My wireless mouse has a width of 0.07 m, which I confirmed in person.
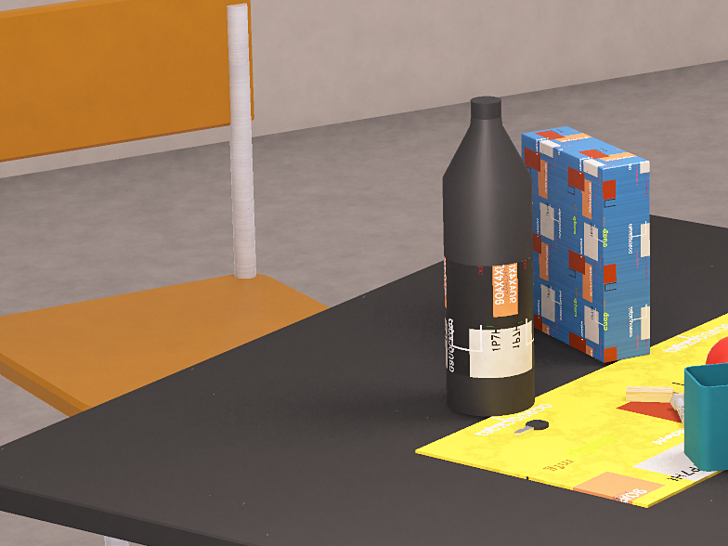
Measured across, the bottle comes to 0.09 m.
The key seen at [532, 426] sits 4.24 m from the camera.
